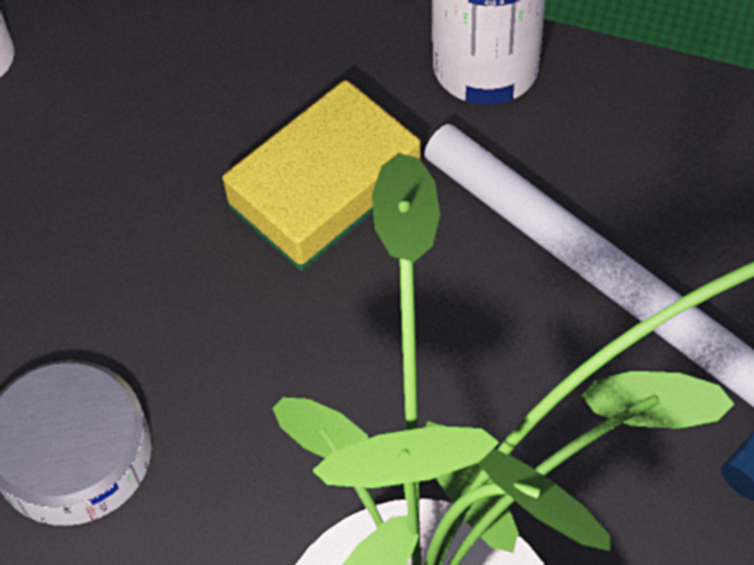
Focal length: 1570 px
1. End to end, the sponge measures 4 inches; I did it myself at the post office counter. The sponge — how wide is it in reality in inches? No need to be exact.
3 inches wide.
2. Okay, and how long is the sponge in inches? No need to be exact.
4 inches, as you mentioned.
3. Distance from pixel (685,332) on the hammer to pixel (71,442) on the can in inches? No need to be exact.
13 inches
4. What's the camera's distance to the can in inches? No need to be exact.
32 inches.
